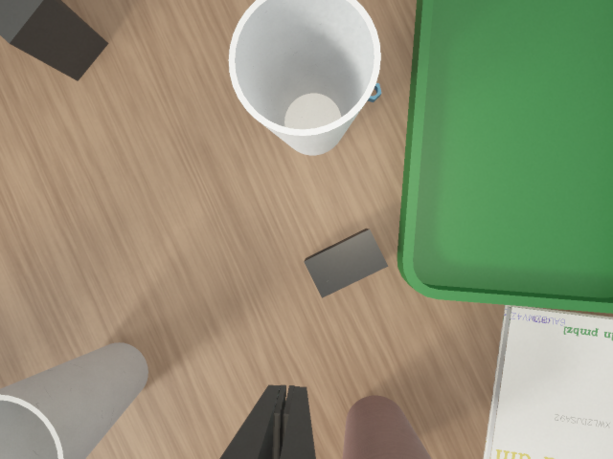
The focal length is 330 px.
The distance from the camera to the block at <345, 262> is 24.6 cm.
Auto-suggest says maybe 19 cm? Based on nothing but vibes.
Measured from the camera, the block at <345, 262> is 24.6 cm away.
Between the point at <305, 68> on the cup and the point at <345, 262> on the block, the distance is 14 cm.
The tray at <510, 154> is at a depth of 25.5 cm.
